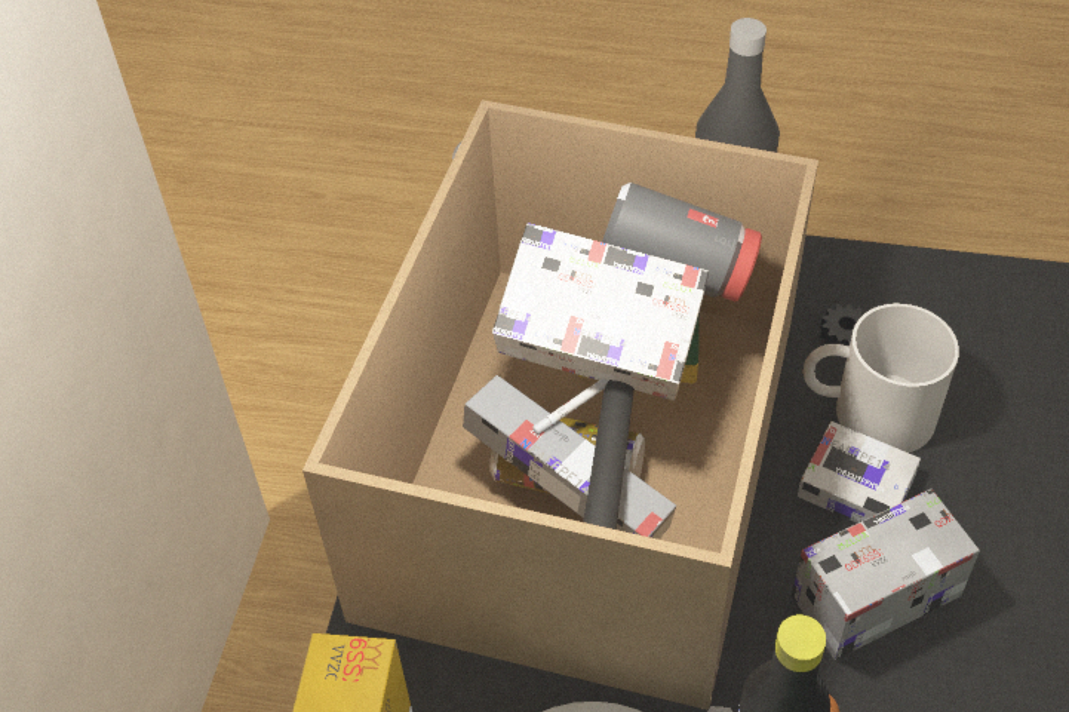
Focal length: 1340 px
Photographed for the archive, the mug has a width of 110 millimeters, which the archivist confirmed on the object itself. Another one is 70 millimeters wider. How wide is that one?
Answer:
180 millimeters
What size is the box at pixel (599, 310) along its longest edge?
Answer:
~158 millimeters
